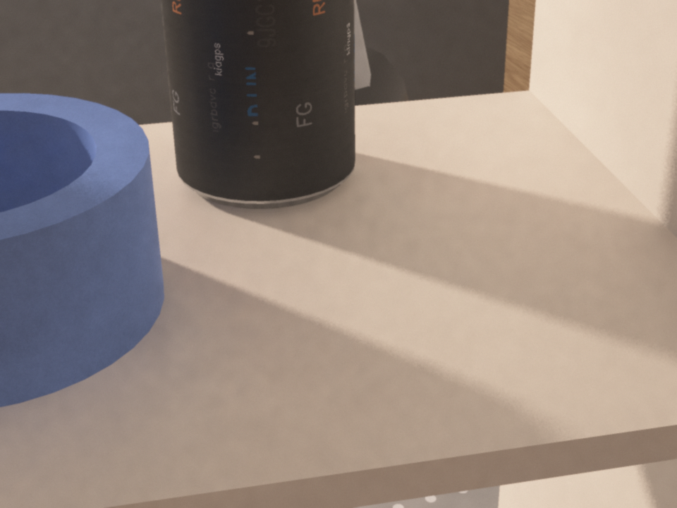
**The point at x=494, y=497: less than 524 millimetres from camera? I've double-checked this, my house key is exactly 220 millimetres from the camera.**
Nope

